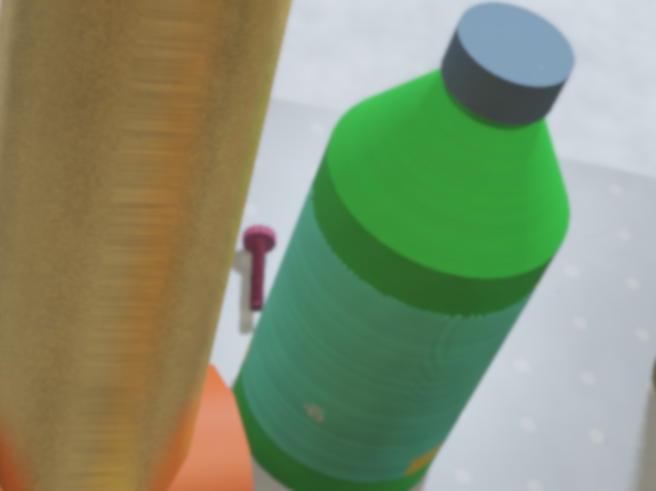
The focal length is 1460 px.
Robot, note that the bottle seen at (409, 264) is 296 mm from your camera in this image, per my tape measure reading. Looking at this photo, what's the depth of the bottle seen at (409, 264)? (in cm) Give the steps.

Distance from the camera = 29.6 cm (as stated)
So the depth is 29.6 cm.
